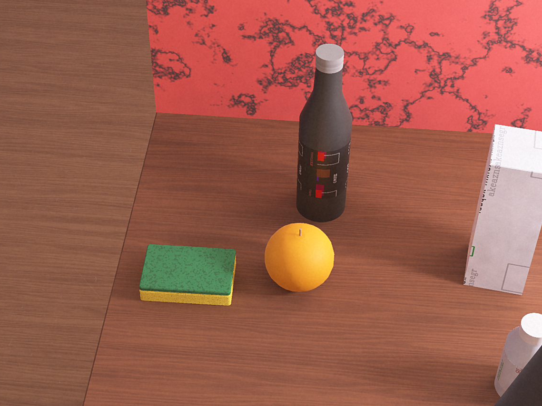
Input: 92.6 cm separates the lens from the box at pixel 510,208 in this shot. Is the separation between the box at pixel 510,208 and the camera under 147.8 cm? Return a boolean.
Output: True
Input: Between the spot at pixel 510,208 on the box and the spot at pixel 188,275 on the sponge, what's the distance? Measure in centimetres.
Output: 30.9
